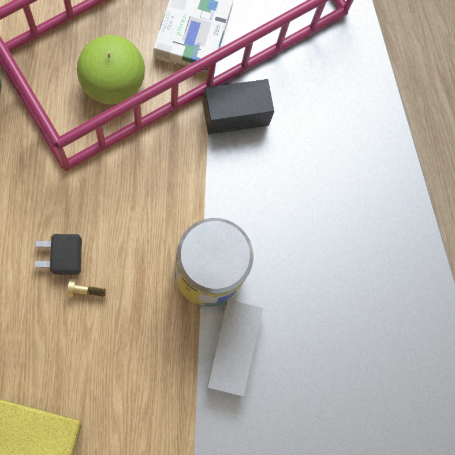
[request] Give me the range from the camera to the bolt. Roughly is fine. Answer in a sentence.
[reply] The camera is separated from the bolt by 34 inches.
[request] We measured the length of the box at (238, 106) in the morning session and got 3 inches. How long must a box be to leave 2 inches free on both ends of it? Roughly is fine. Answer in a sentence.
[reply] It works out to 7 inches.
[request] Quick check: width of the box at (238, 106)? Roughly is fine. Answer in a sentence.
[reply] In reality, the box at (238, 106) is 2 inches wide.
